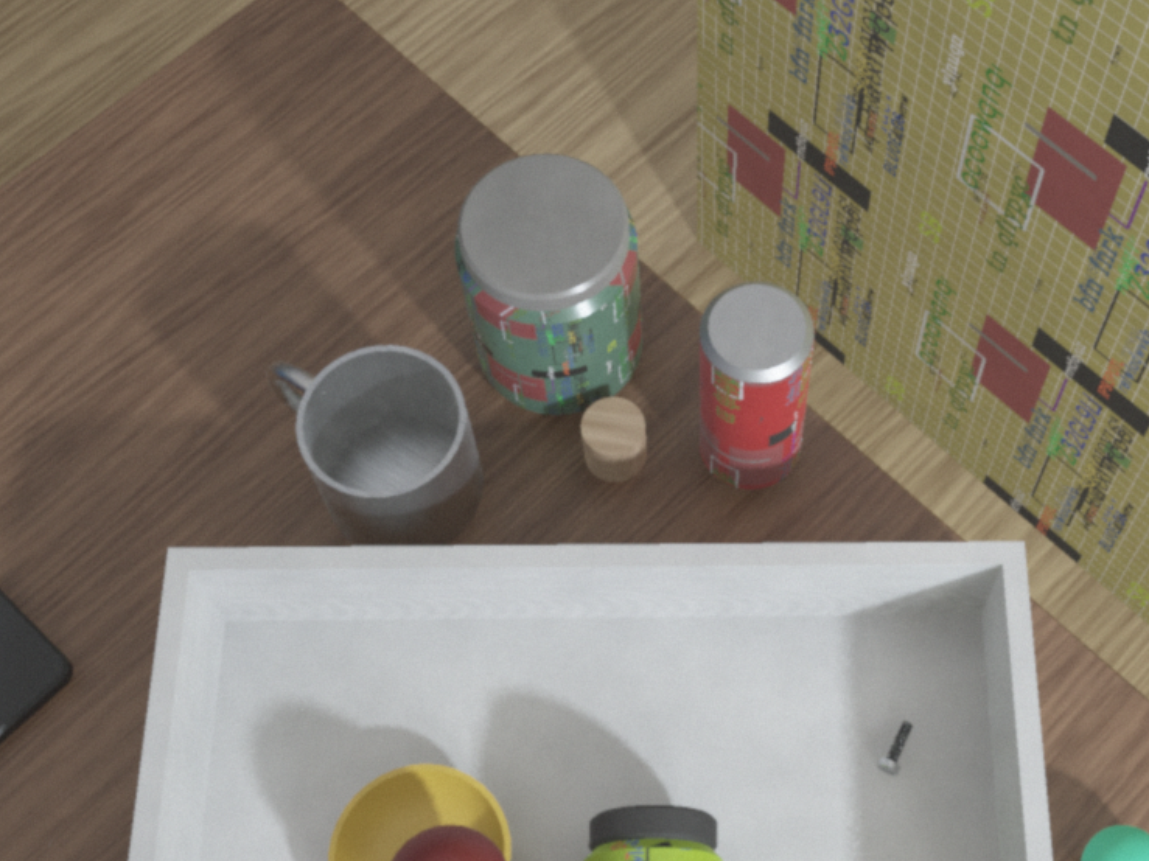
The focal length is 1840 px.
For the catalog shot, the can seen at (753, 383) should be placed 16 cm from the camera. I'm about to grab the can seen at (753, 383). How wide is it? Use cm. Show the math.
Depth ≈ 86.5 cm
Endpoints: (700, 385), (807, 385)
Apparent size = 807 - 700 = 107 px
True size = depth * apparent size / focal length = 86.5 * 107 / 1840 = 5.0 cm
